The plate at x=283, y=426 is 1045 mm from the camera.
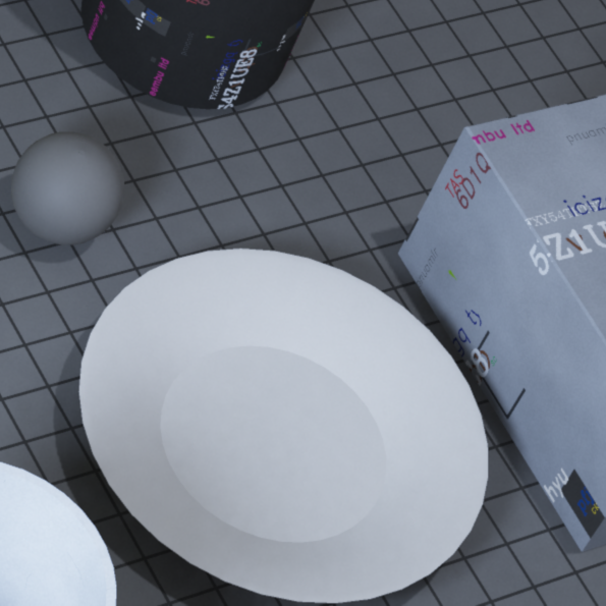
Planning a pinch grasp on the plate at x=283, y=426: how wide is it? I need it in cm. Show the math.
Distance from the camera = 104.5 cm, as given
Edges: (92, 330), (474, 521)
Size in pixels = sqrt((474 - 92)^2 + (521 - 330)^2) = 427 px
Focal length: about 3100 px
Actual size = distance from the camera * size in pixels / focal length = 104.5 * 427 / 3100 = 14.4 cm
